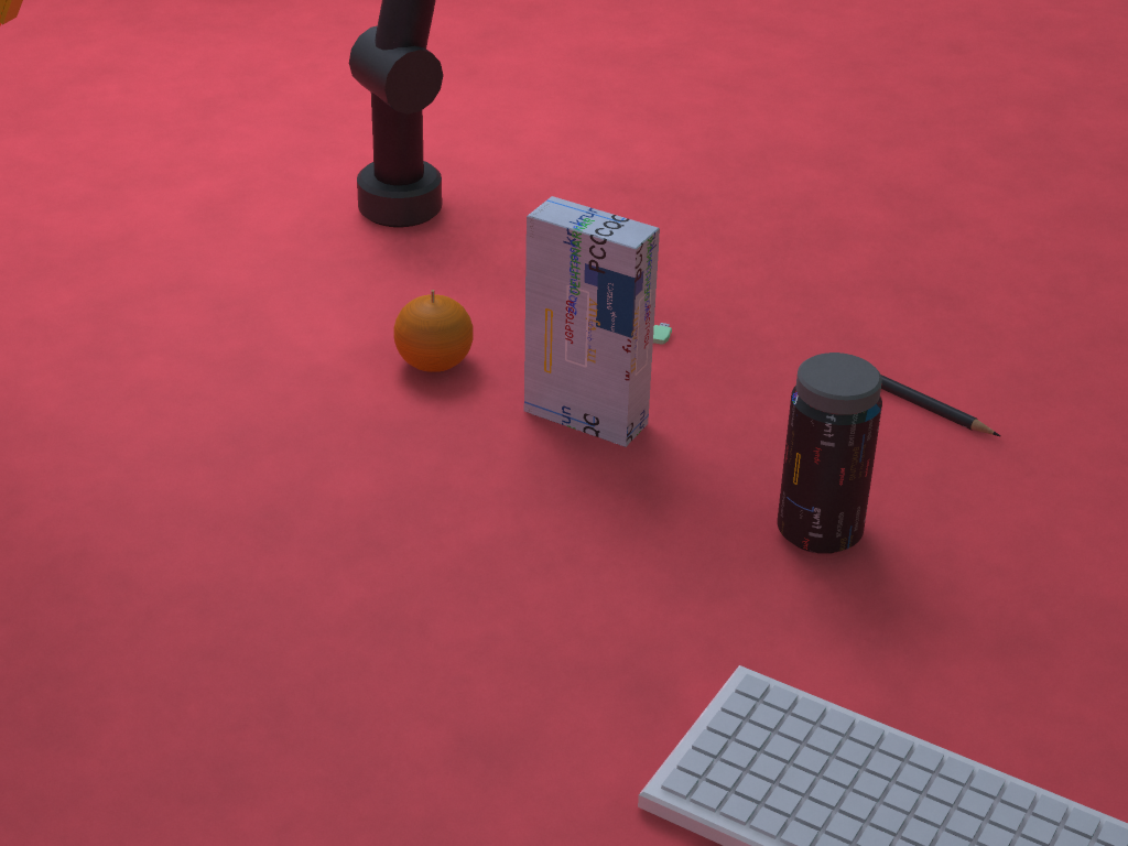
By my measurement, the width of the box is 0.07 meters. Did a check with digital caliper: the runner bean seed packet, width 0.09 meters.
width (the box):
0.07 meters
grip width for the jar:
0.04 meters
